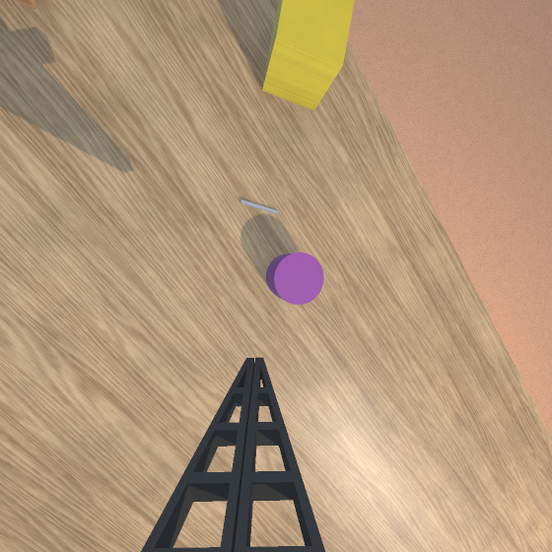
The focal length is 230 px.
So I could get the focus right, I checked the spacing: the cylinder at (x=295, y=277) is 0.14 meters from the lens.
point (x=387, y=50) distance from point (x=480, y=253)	0.952 meters
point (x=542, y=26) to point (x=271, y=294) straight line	1.972 meters
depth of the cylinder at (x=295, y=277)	0.14 meters
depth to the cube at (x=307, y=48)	0.119 meters
